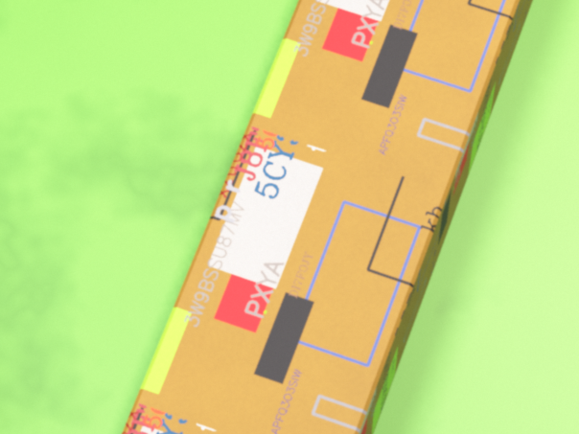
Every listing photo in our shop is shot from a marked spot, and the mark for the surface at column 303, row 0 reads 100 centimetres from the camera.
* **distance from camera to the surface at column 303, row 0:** 100 centimetres.
